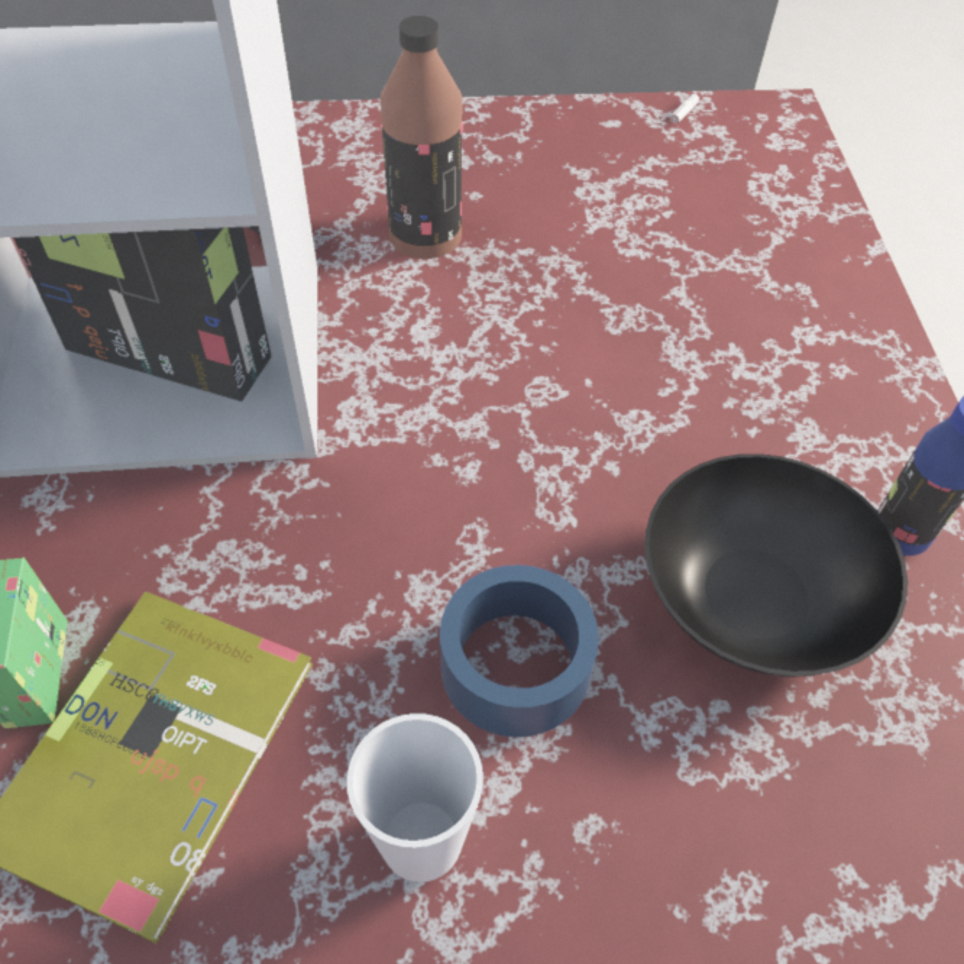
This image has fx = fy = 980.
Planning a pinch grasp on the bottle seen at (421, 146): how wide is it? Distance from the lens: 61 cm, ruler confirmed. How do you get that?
Distance = 61.0 cm (from the question)
Opposite edges: (382, 137), (461, 137)
Apparent span = 461 − 382 = 79 px
Real span = distance × apparent span / focal length = 61.0 × 79 / 980 = 4.9 cm
